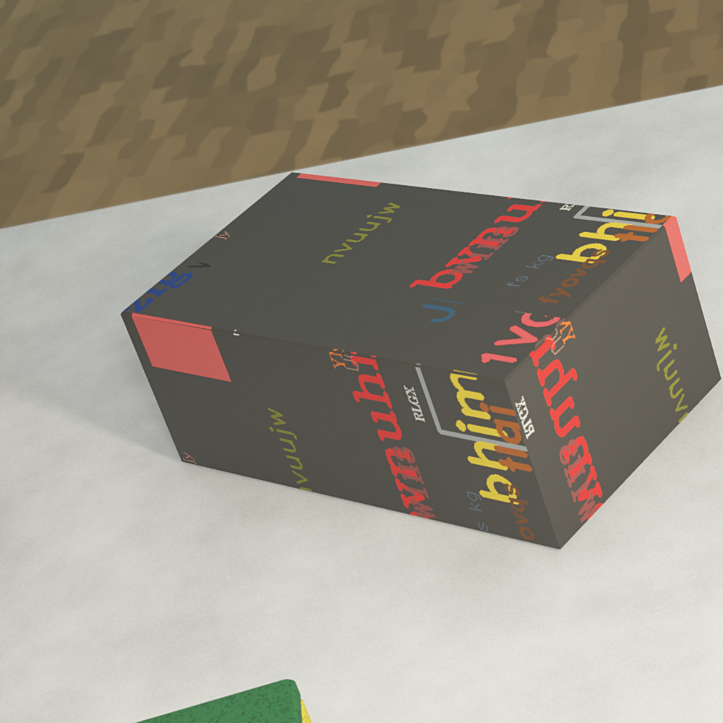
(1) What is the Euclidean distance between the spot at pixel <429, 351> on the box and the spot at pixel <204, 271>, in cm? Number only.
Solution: 12
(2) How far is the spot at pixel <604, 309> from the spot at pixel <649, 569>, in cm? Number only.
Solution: 8.1
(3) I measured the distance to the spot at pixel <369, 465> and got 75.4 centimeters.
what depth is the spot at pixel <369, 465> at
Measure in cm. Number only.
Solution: 75.4
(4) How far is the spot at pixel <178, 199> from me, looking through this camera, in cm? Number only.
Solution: 99.5
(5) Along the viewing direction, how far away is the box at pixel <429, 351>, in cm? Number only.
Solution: 71.4
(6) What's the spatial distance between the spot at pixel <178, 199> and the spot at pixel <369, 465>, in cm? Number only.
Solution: 27
